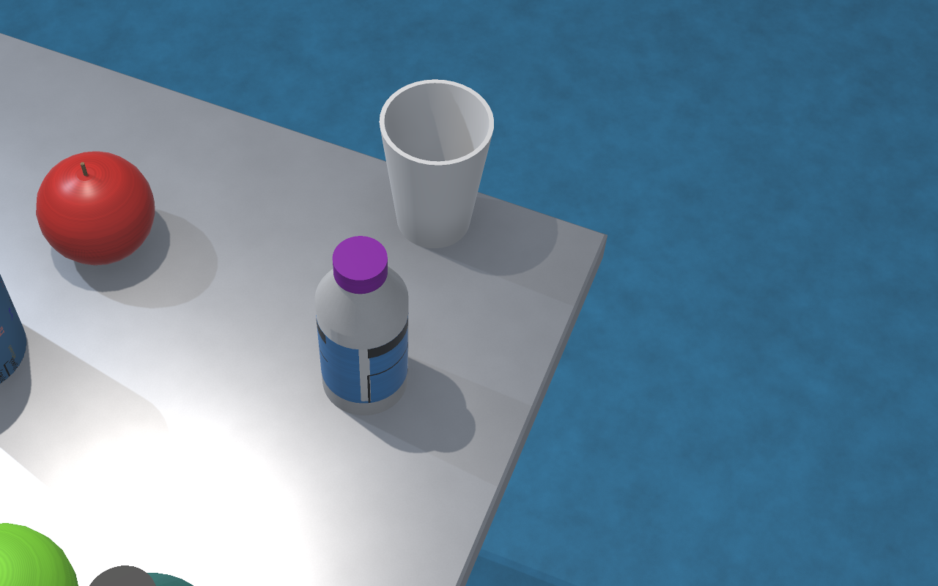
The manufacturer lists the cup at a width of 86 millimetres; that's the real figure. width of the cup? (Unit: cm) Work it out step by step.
Actual size = 8.6 cm (from the question)
So the width is 8.6 cm.
